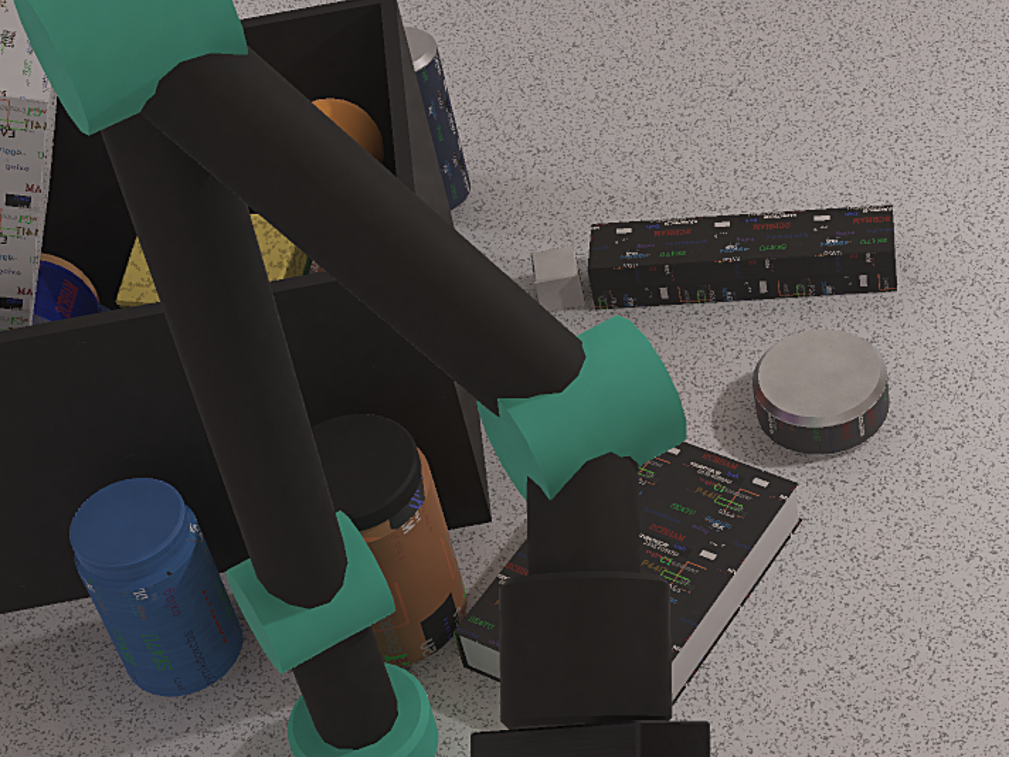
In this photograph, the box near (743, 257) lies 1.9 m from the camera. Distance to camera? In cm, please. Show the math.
Depth ≈ 190.0 cm (as stated)
There's nothing to calculate: the depth is 190.0 cm.
